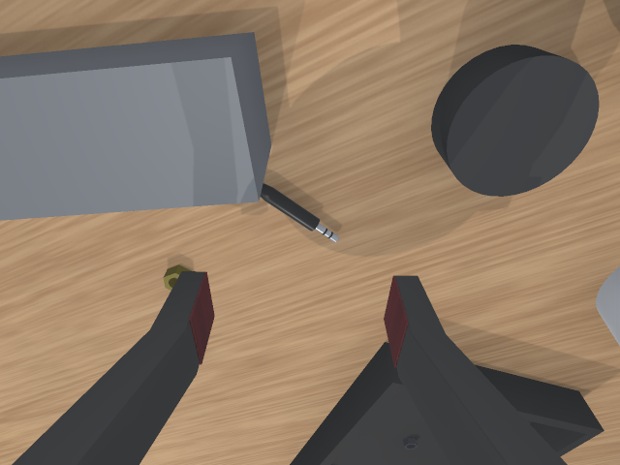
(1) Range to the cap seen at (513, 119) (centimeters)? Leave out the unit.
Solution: 12.5
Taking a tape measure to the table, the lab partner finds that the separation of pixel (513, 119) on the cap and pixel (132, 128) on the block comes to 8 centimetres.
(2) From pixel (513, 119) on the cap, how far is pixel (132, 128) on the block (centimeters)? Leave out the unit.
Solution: 8
